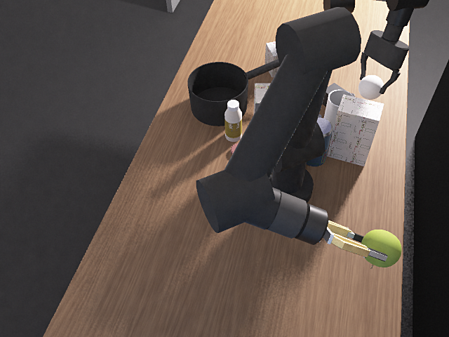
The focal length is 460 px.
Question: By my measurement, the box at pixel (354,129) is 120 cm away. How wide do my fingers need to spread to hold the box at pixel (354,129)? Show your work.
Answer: Depth ~ 120.0 cm (from the question)
Opposite edges: (334, 124), (374, 135)
Span in the image = sqrt((374 - 334)**2 + (135 - 124)**2) = 41 px
Physical span = depth * span in the image / focal length = 120.0 * 41 / 460 = 10.7 cm
